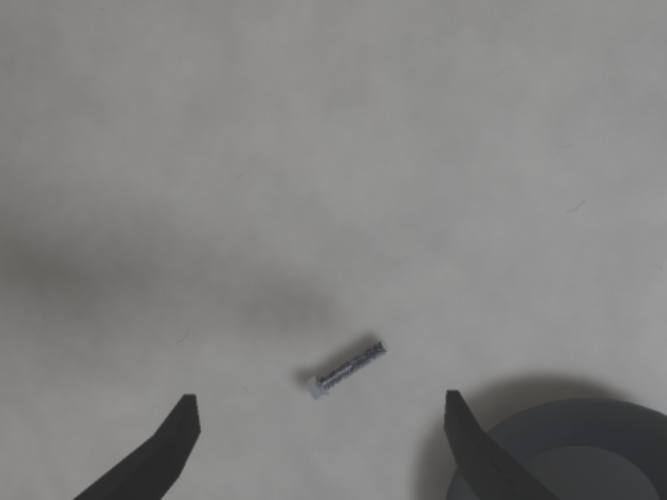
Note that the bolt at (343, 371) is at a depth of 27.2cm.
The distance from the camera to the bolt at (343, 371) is 27.2cm.
